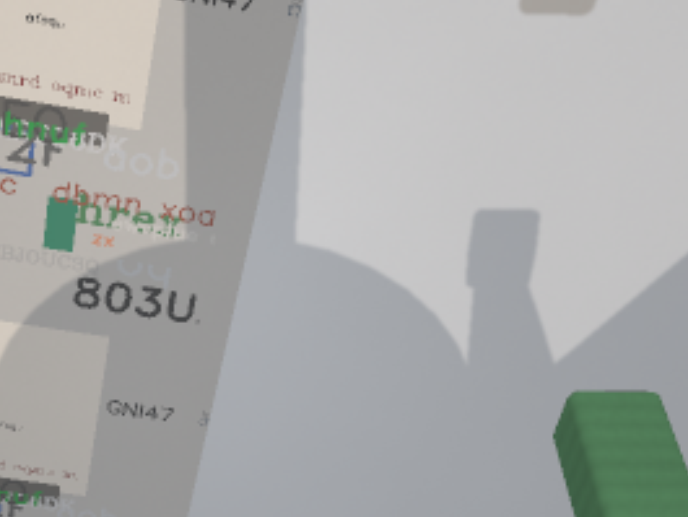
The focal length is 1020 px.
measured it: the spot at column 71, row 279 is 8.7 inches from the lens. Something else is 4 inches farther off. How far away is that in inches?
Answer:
12.7 inches
